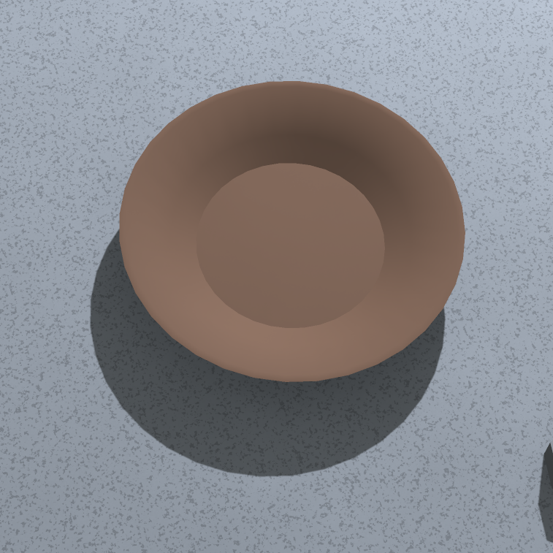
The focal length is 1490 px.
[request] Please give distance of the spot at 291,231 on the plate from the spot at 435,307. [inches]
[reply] ~2.9 inches
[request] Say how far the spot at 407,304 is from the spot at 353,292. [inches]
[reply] ~1 inch
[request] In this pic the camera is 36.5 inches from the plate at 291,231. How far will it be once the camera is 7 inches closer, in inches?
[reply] 29.5 inches
